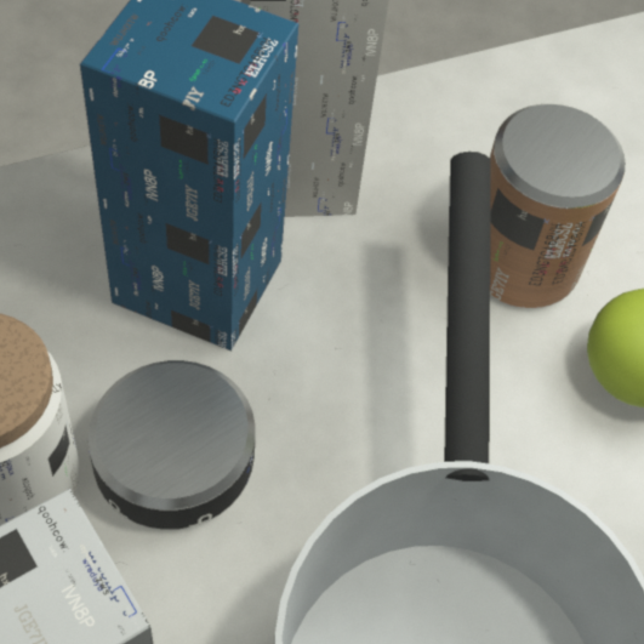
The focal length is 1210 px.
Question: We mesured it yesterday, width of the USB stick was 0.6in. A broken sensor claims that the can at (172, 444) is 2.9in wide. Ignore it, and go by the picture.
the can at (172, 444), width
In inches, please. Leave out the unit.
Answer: 3.3

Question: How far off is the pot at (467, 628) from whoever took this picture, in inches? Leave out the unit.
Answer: 24

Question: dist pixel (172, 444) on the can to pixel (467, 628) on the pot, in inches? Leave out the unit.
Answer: 6.9

